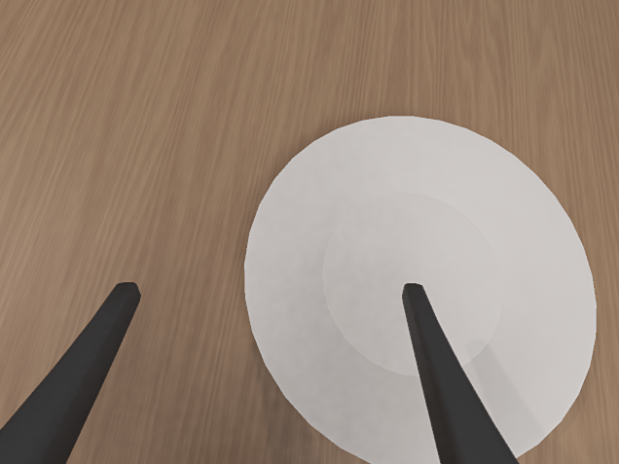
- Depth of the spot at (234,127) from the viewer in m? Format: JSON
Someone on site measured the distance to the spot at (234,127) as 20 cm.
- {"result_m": 0.2}
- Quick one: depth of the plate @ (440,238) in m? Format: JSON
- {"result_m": 0.187}
